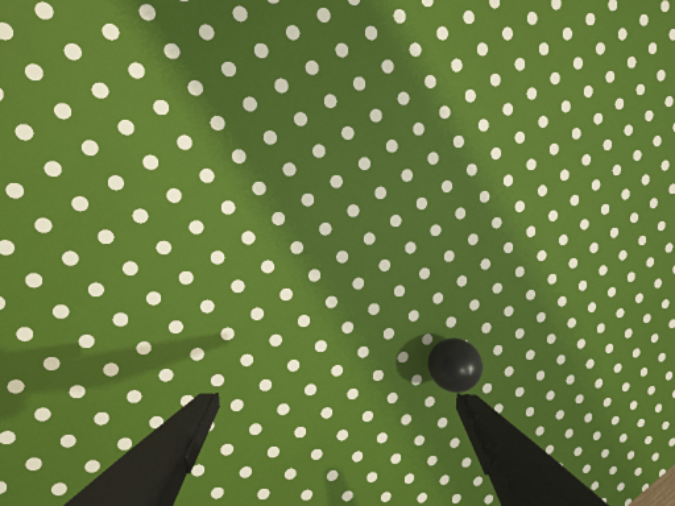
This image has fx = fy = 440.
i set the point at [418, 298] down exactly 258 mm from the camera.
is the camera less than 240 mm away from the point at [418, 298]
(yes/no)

No

